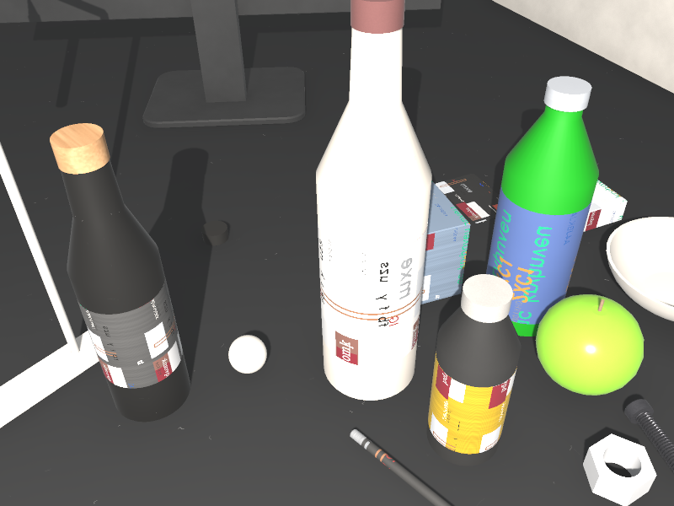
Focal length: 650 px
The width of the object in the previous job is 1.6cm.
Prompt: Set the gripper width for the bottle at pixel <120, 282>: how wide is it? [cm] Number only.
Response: 5.7

